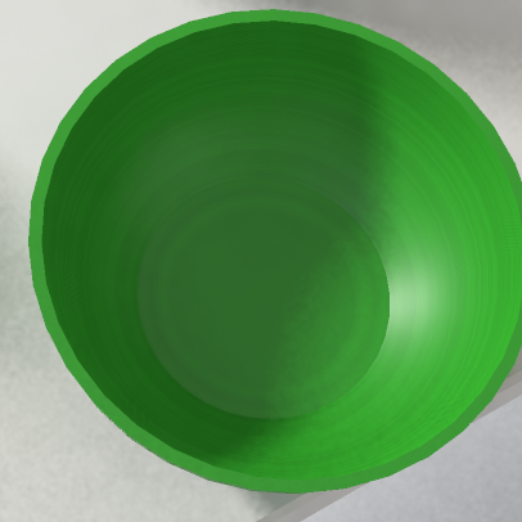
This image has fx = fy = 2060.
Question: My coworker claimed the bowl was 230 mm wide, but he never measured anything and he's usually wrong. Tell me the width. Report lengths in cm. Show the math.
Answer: Distance from the camera ~ 47.0 cm
Edges: (104, 72), (462, 430)
Span in the image = sqrt((462 - 104)**2 + (430 - 72)**2) = 506 px
Actual span = distance from the camera * span in the image / focal length = 47.0 * 506 / 2060 = 11.5 cm
